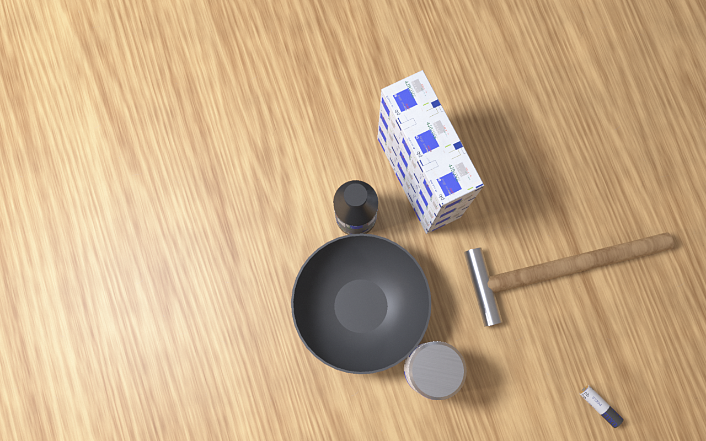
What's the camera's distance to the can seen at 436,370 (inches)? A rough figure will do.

37 inches.

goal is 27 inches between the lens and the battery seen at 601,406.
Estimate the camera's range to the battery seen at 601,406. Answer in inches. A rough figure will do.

40 inches.

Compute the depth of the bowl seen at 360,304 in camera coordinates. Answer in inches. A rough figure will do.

42 inches.

